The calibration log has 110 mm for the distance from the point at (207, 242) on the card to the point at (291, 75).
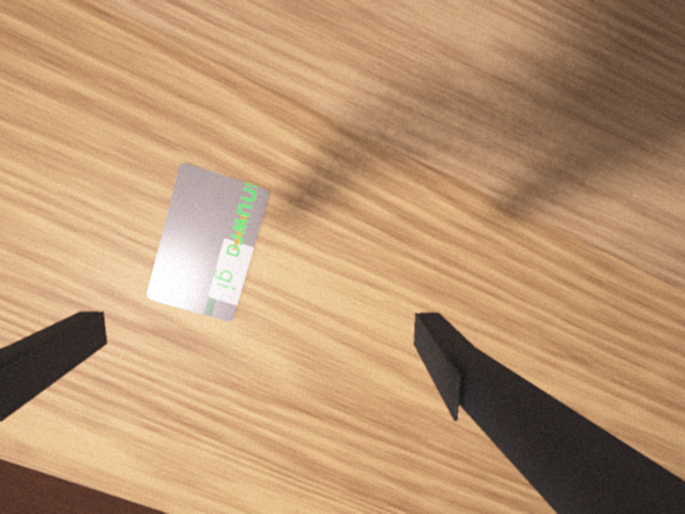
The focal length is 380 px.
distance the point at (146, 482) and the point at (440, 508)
209 mm
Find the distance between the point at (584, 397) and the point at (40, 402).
366 mm
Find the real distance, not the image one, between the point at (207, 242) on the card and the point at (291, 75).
110 mm
